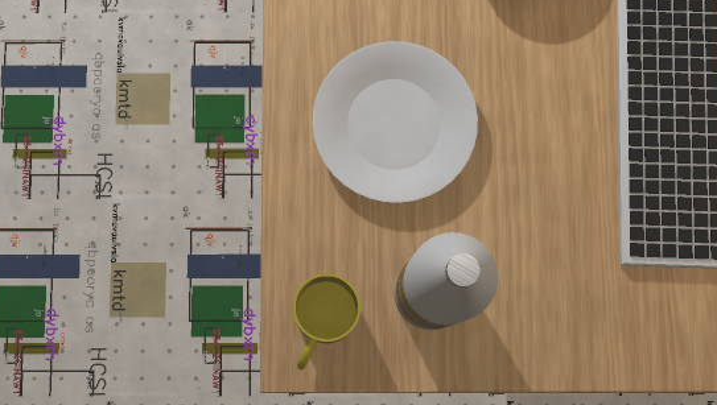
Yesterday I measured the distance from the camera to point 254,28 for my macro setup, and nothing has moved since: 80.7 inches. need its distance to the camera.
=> 80.7 inches
